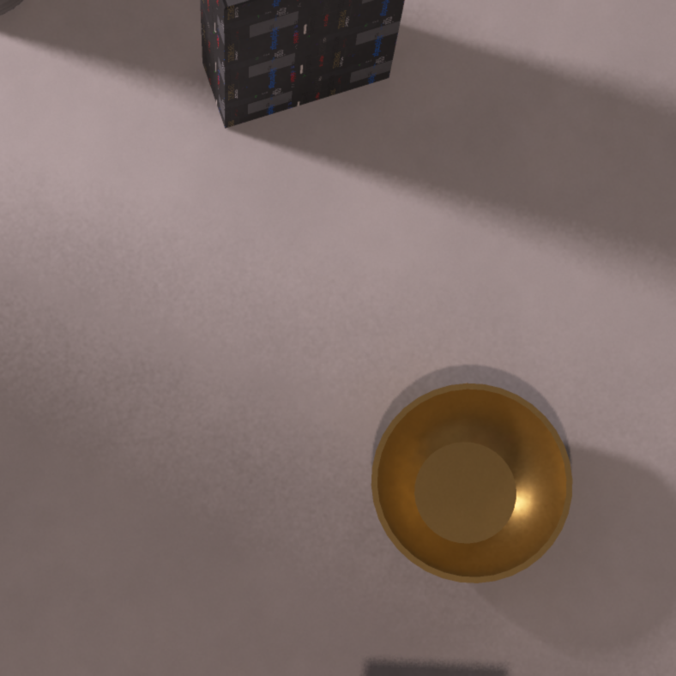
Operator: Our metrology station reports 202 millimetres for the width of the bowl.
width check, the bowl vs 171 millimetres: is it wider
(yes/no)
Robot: Yes
